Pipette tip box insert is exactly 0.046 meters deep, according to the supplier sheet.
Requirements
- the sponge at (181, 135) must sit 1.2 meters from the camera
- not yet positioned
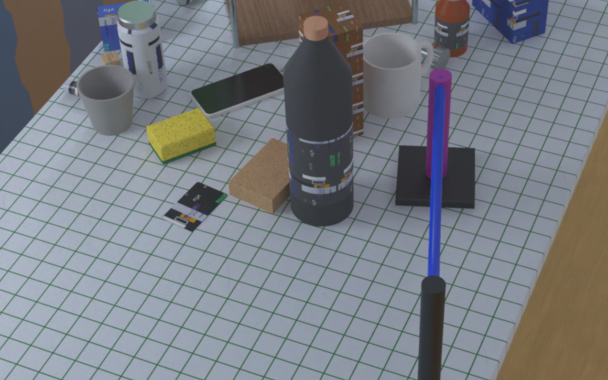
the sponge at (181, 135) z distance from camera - 1.9 meters.
